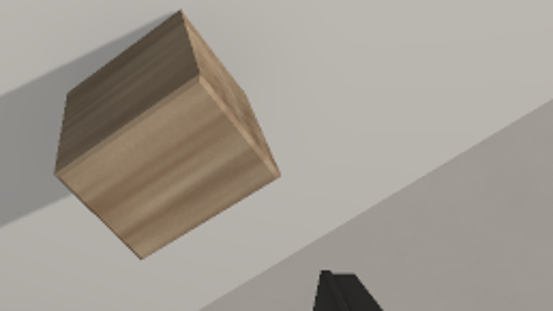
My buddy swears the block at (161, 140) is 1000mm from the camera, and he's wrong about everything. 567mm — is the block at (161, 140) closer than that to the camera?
Yes
